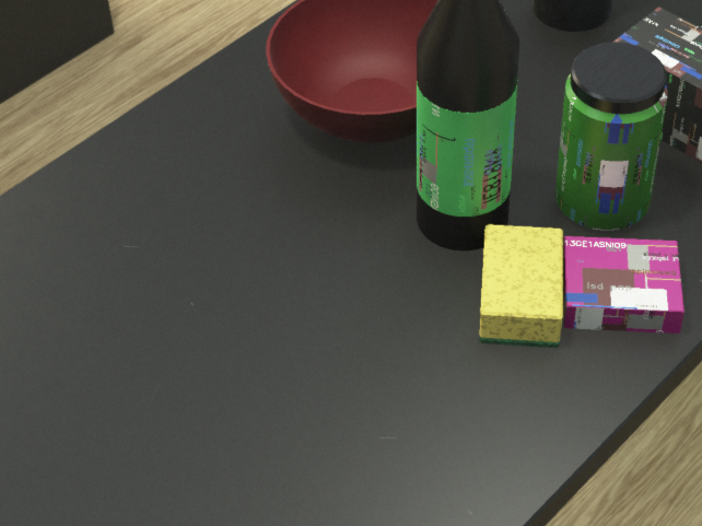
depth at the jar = 109 cm
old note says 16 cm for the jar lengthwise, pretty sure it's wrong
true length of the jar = 15 cm
